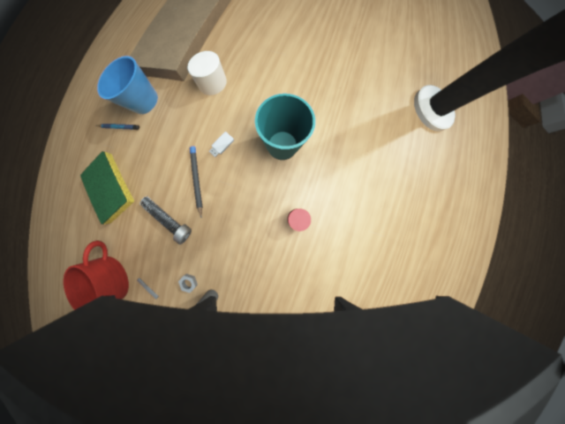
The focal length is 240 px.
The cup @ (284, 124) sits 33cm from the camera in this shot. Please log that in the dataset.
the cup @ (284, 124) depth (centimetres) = 33
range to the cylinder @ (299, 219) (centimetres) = 32.4
